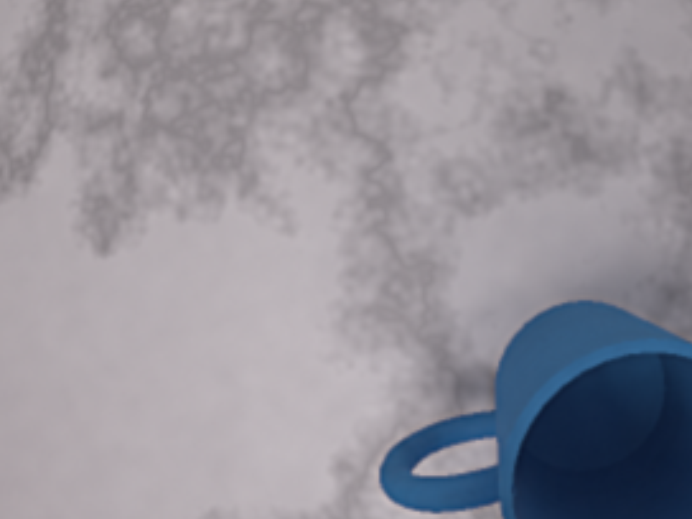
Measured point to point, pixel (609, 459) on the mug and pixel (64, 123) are 10.7 inches apart.
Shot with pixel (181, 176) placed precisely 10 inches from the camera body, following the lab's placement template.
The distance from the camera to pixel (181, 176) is 10 inches.
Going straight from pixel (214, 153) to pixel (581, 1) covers 5.6 inches.
